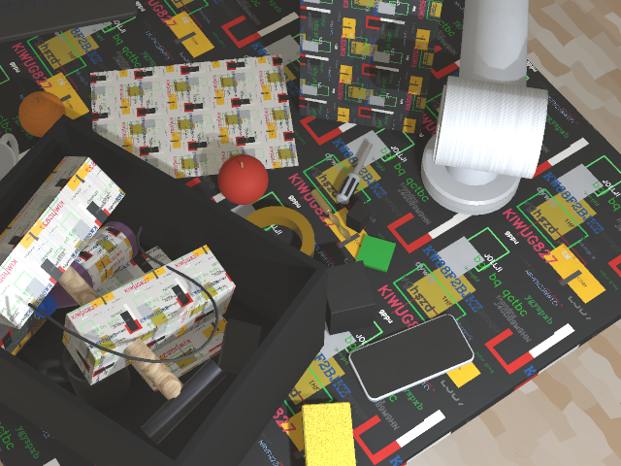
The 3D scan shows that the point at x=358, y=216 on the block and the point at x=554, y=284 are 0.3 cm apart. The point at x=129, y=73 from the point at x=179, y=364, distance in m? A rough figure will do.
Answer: approx 0.6 m
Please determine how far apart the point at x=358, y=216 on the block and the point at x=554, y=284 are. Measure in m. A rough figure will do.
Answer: 0.3 cm can't be right. It looks like about 0.3 m.
